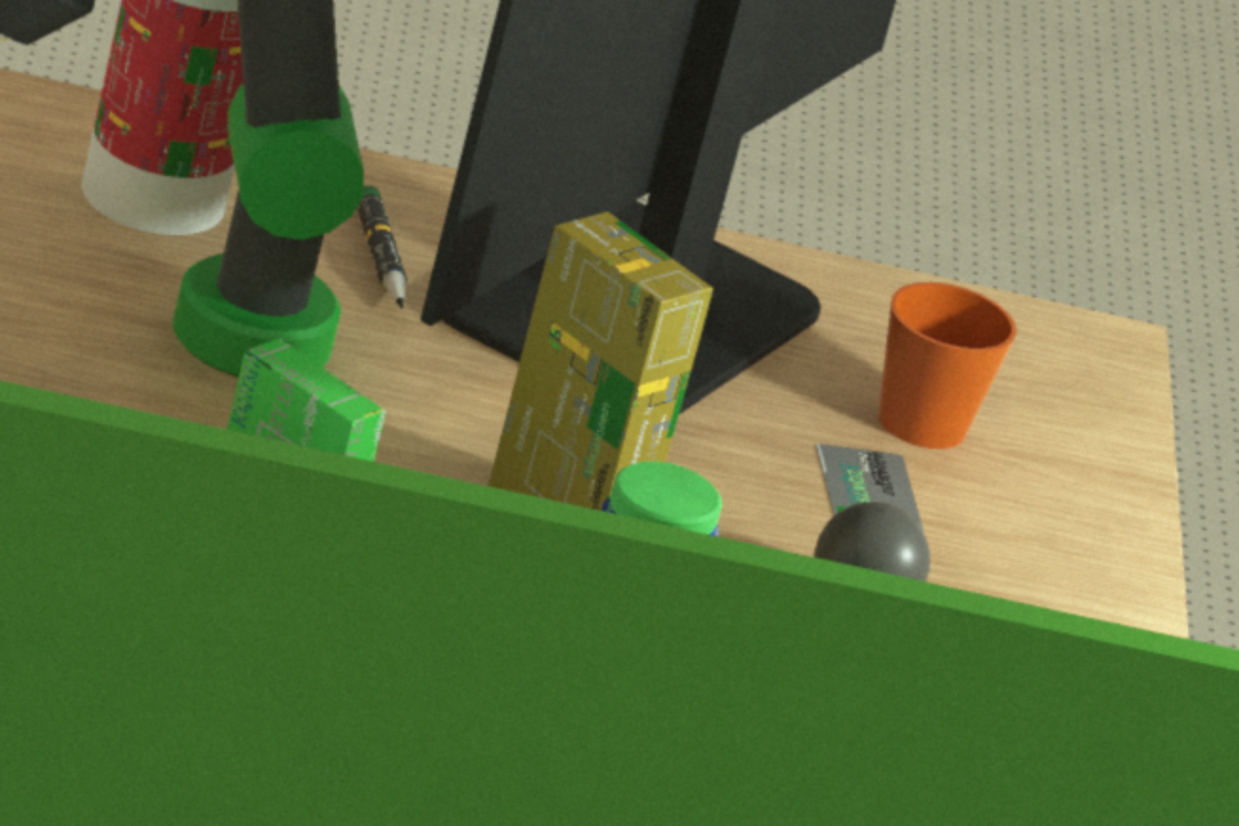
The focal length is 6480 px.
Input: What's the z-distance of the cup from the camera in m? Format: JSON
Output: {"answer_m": 3.84}
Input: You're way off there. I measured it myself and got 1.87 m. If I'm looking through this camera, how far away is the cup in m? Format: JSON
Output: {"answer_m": 1.87}
